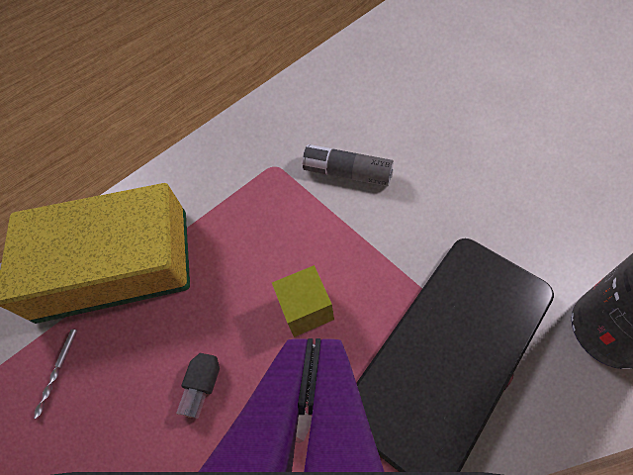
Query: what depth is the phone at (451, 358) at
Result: 26.6 cm
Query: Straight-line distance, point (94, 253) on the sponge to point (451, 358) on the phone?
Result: 23.6 cm
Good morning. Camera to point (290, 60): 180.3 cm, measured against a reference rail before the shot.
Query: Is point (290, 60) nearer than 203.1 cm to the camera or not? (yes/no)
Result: yes
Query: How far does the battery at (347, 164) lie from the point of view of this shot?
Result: 34 cm
